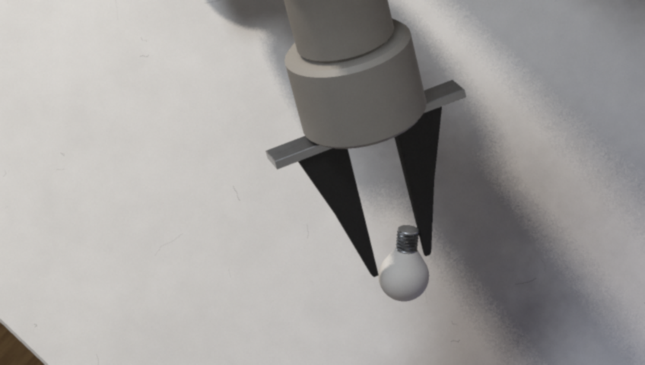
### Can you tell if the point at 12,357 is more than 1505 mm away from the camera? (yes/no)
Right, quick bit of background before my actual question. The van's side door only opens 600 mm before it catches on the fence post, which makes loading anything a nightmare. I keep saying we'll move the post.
yes

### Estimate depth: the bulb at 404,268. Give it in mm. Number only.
1132

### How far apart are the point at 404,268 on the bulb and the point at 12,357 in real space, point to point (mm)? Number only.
1075

